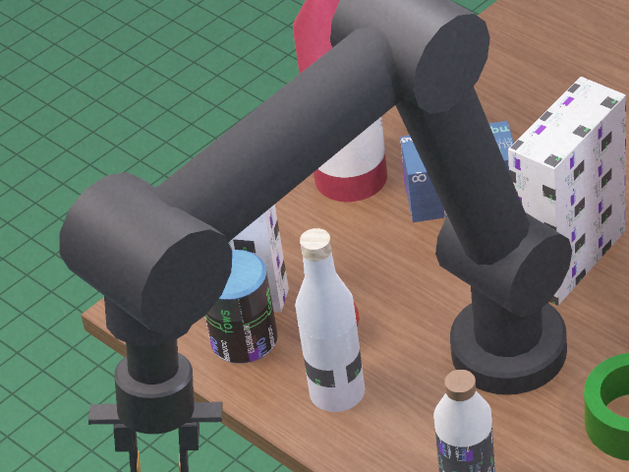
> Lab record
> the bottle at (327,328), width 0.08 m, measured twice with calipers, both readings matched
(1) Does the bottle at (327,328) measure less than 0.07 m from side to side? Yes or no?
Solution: No.
